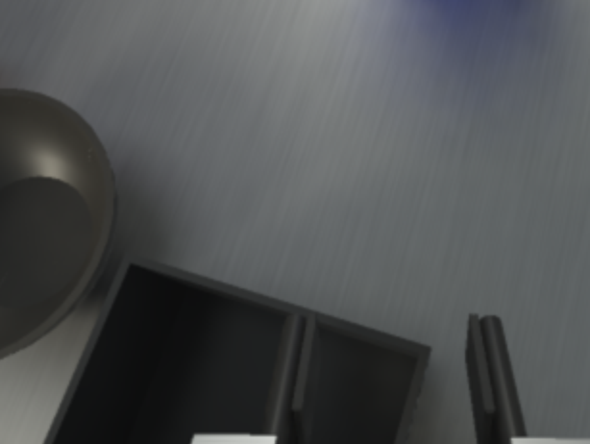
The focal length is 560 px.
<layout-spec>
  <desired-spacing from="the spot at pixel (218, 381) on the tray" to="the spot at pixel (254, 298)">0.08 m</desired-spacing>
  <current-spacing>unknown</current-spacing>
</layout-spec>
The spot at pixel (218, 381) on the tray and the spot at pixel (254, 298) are 0.06 m apart.
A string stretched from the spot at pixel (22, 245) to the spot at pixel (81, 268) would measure 0.03 m.
